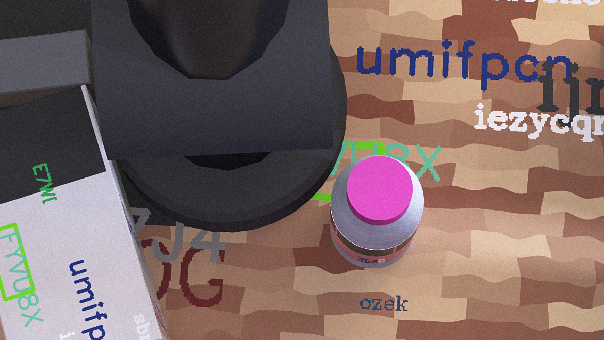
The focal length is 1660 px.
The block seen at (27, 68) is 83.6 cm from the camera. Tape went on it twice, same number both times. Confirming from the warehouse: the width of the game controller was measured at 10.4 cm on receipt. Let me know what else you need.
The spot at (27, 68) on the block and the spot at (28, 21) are 4.1 cm apart.
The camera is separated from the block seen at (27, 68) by 83.6 cm.
